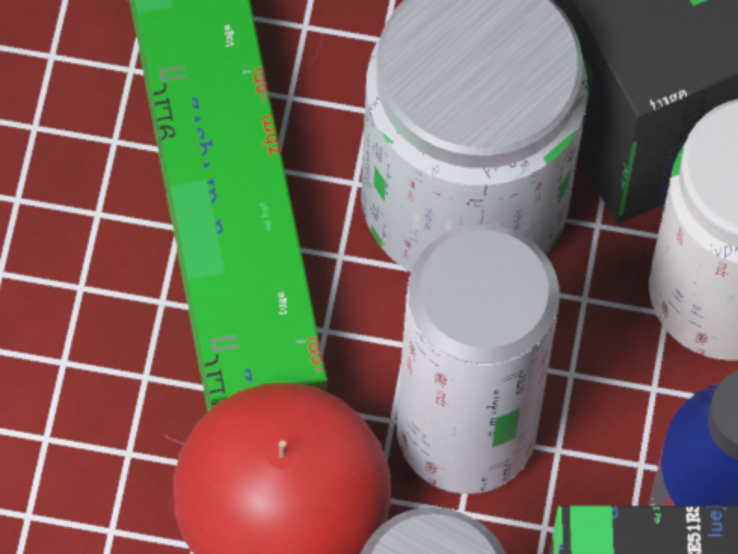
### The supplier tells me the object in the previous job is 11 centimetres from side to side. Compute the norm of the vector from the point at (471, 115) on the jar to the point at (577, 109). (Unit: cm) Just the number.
4

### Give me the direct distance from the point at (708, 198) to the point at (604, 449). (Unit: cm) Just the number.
13

